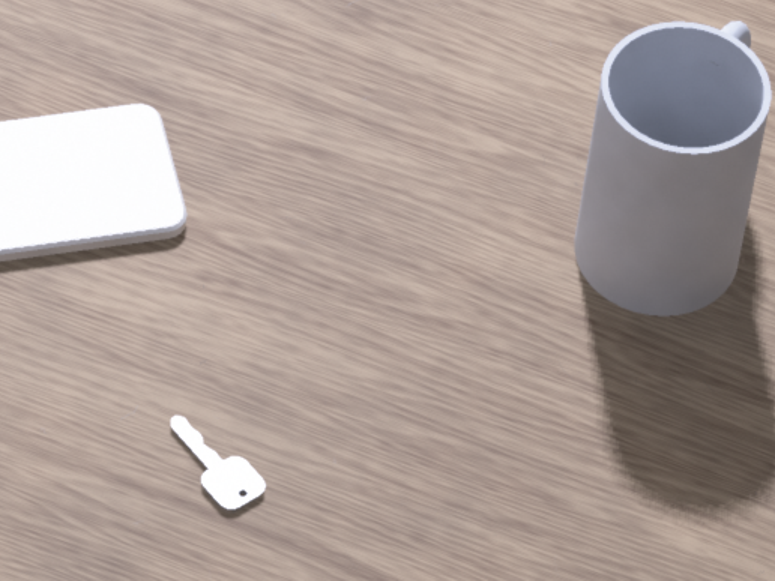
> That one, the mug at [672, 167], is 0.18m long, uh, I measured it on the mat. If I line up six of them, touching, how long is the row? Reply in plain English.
That comes to 1.08m.
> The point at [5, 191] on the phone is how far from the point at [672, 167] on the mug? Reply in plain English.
Straight line: 0.41m.
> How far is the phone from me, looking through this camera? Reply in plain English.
That's 3.78m.
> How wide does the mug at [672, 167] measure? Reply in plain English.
0.1m wide.
